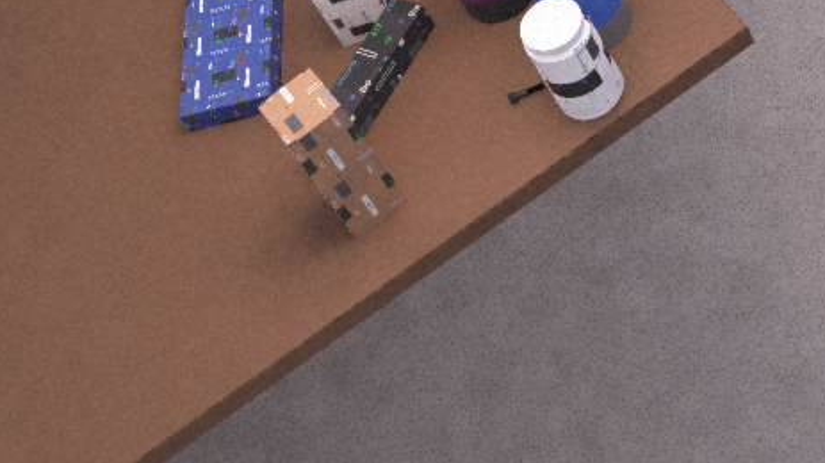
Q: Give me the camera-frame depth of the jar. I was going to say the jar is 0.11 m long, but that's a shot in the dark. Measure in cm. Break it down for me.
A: Real size ~ 14.5 cm
Opposite edges: (538, 2), (603, 113)
Size in pixels = sqrt((603 - 538)**2 + (113 - 2)**2) = 129 px
Focal length ~ 3160 px
Depth = focal length * real size / size in pixels = 3160 * 14.5 / 129 = 355.2 cm
